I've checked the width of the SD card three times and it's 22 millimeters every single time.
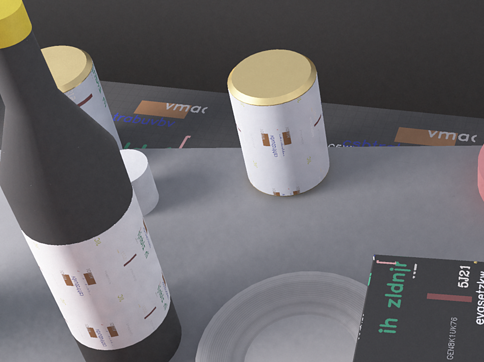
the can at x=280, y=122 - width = 72 millimeters
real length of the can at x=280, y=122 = 126 millimeters
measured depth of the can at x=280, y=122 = 738 millimeters
